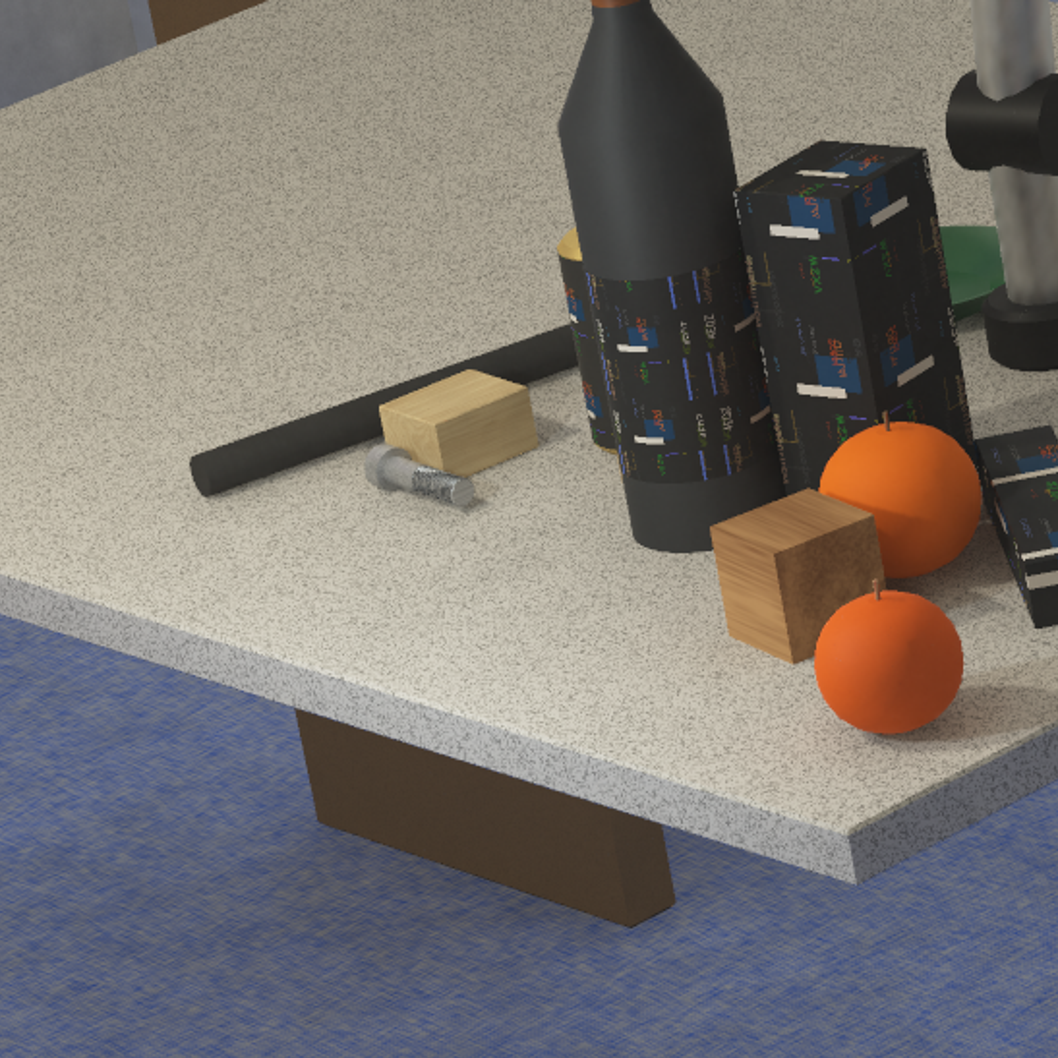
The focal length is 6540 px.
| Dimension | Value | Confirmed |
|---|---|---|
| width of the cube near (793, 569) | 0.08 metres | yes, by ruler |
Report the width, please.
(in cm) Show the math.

True size ≈ 8.0 cm (as stated)
So the width is 8.0 cm.
